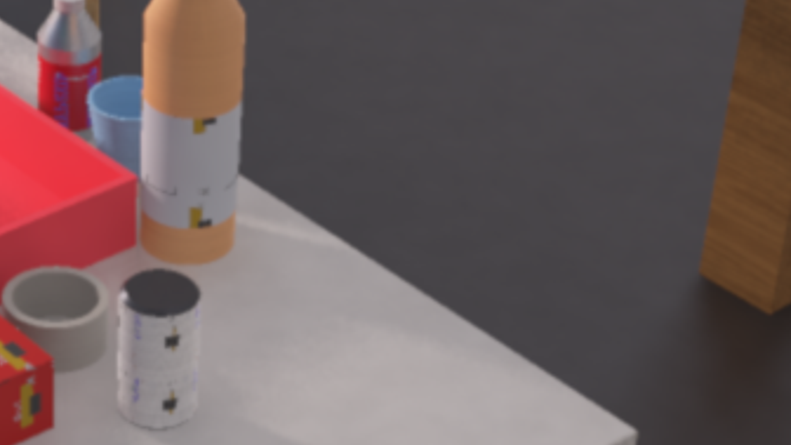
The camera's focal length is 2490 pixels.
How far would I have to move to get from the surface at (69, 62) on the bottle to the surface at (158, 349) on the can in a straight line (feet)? About 1.5 ft
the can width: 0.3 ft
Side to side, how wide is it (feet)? 0.3 ft
